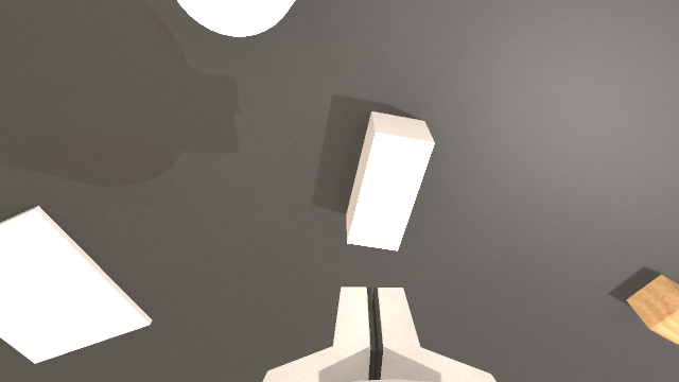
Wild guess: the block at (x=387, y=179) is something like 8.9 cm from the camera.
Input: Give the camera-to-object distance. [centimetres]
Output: About 18 cm.
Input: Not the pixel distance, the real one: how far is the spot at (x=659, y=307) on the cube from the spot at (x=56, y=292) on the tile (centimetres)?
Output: About 35.1 cm.
